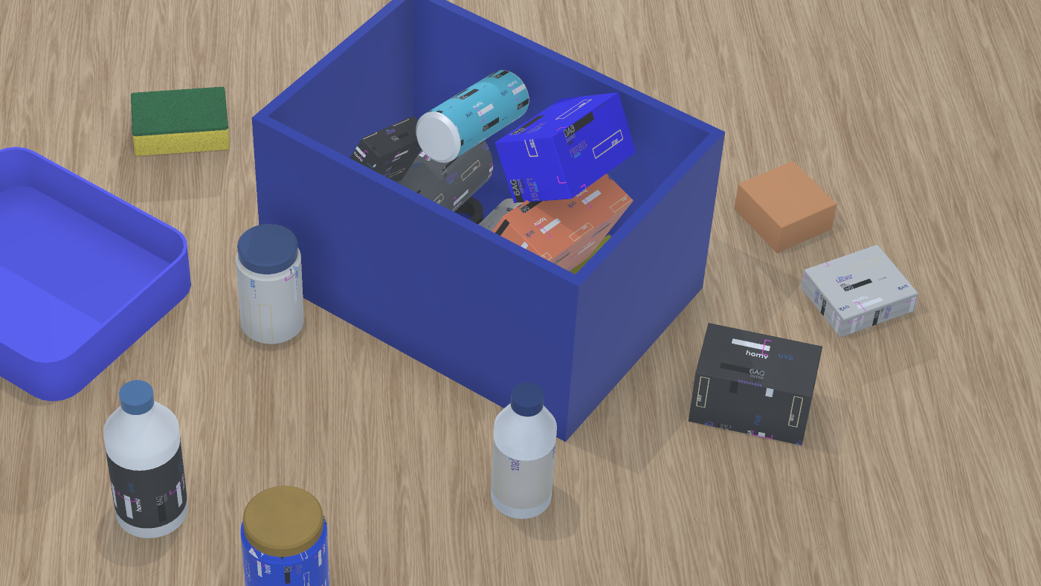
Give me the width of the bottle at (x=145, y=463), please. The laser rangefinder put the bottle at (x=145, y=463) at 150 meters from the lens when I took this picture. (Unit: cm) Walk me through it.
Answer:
150 meters can't be right, so I'll go by the picture.
Depth: about 196.0 cm
Opposite edges: (108, 463), (181, 454)
Span in pixels = sqrt((181 - 108)^2 + (463 - 454)^2) = 74 px
Focal length: about 2170 px
Actual span = depth * span in pixels / focal length = 196.0 * 74 / 2170 = 6.7 cm
